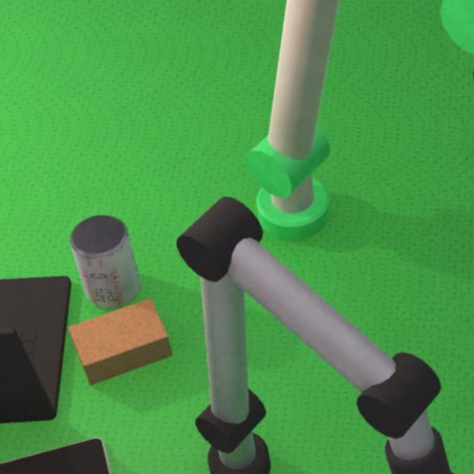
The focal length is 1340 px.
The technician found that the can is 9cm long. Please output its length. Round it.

9cm.

